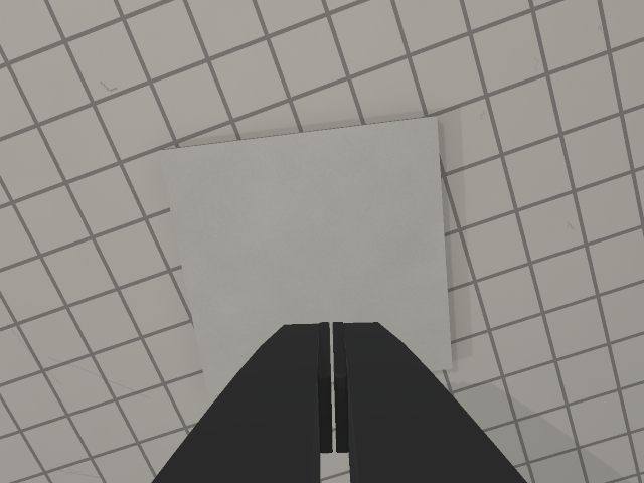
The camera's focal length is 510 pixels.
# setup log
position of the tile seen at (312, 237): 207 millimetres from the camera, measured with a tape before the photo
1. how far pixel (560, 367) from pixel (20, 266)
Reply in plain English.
I get 240 millimetres.
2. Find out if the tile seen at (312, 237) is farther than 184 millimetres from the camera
yes
